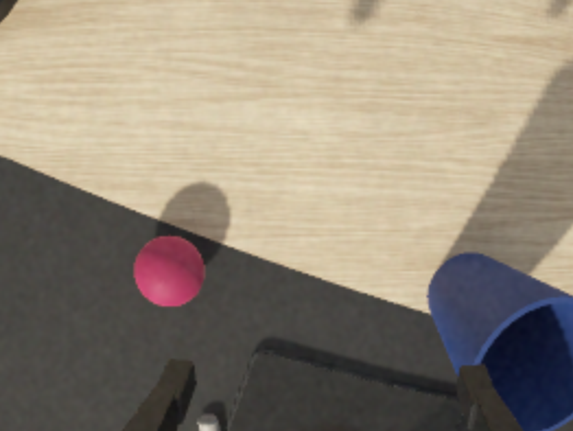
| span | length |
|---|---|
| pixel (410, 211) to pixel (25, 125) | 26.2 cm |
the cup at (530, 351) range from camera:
30.8 cm
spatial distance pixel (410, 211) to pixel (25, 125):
26.2 cm
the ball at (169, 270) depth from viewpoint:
30.7 cm
